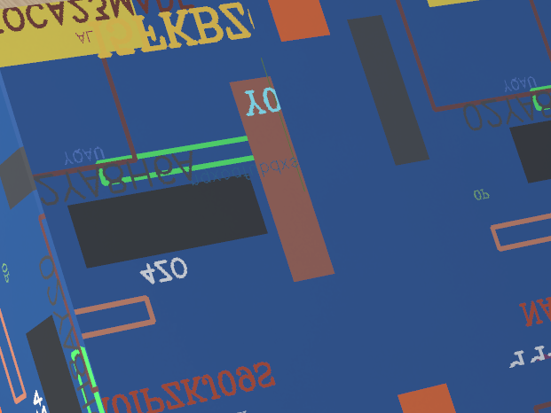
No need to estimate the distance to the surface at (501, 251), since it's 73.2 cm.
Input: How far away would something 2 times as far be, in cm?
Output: 146.4 cm
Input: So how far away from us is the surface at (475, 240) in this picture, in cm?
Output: approximately 72.9 cm
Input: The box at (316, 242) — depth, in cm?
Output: approximately 70.4 cm
